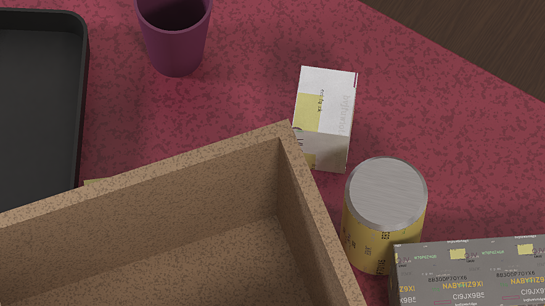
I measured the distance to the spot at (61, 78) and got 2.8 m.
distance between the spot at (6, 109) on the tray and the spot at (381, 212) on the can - 0.52 m.
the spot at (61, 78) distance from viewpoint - 2.8 m.
